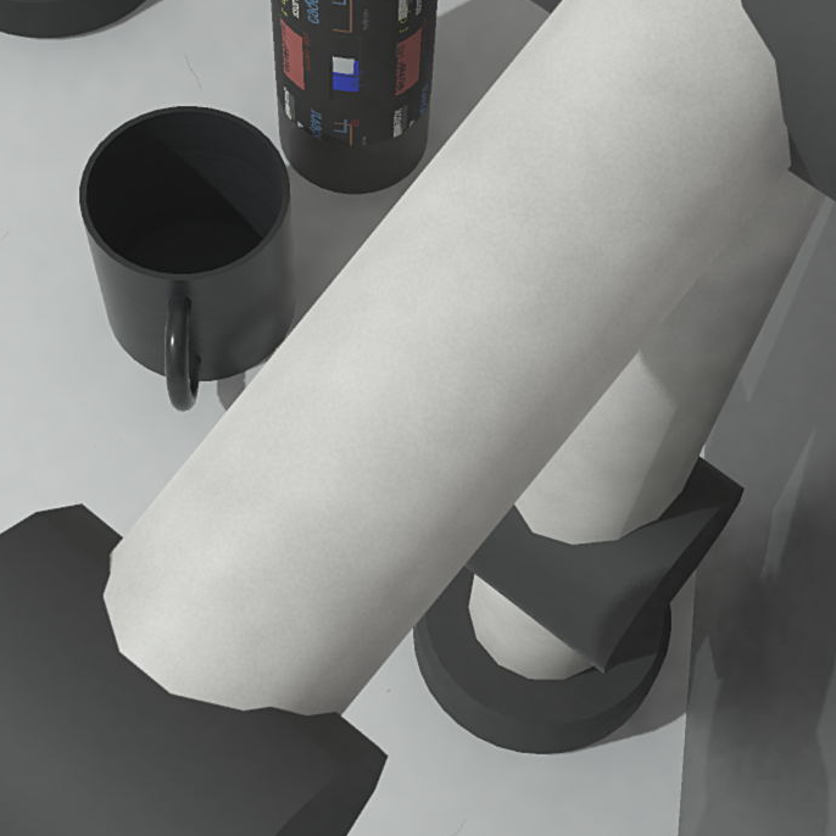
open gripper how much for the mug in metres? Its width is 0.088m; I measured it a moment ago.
0.088
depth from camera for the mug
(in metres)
0.812
